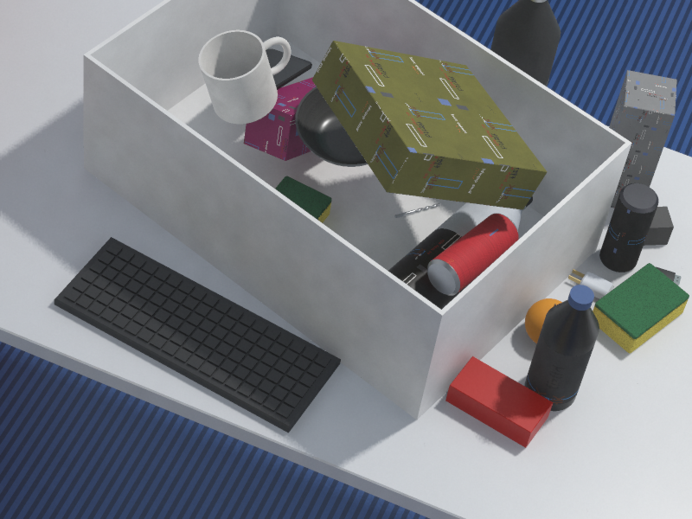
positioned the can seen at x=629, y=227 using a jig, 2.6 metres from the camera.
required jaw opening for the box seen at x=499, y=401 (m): 0.07
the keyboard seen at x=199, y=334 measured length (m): 0.37
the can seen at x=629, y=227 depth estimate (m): 2.6
